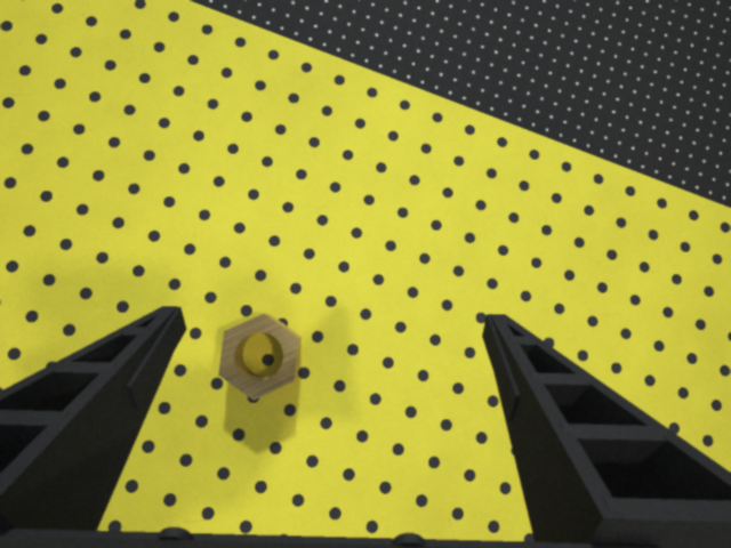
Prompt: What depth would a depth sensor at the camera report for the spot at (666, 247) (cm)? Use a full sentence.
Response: The scene depth at the spot at (666, 247) is 26.2 cm.

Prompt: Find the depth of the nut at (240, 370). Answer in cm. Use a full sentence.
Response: Measured from the camera, the nut at (240, 370) is 22.1 cm away.

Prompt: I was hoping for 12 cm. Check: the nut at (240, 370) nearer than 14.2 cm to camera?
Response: no

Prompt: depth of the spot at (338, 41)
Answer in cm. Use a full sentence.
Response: The camera sees the spot at (338, 41) at a depth of 101.2 cm.

